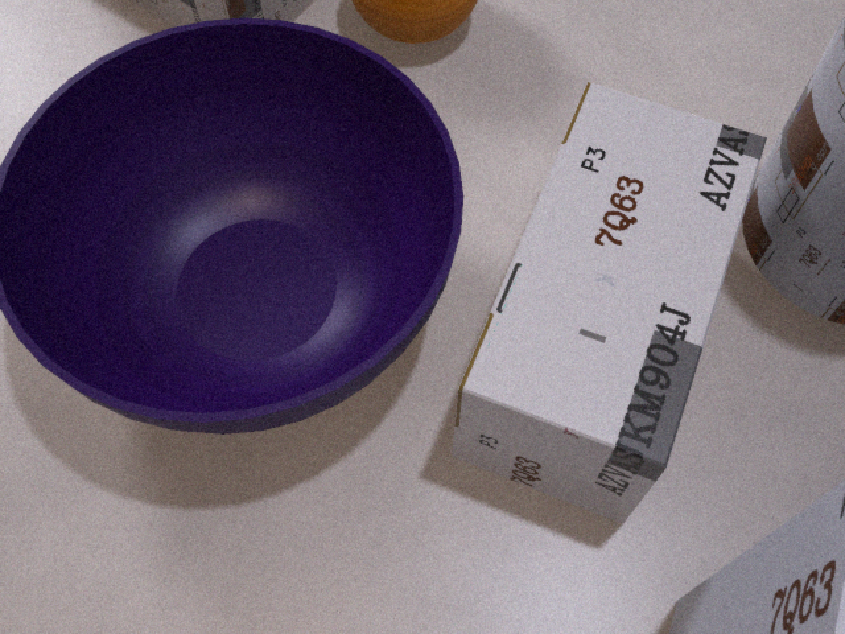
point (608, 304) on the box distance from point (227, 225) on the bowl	17.1 cm.
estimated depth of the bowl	39.5 cm.
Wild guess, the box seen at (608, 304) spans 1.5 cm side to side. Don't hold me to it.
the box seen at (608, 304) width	6.6 cm.
